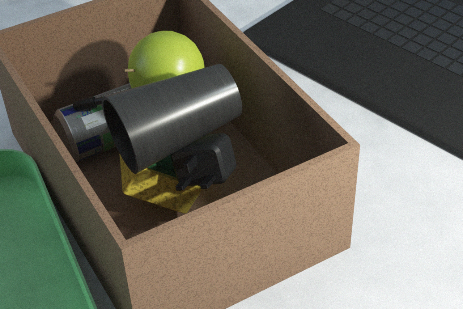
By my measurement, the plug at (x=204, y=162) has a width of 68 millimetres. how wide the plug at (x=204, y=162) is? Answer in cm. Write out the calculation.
Actual size = 6.8 cm (your figure)
There's nothing to calculate: the width is 6.8 cm.
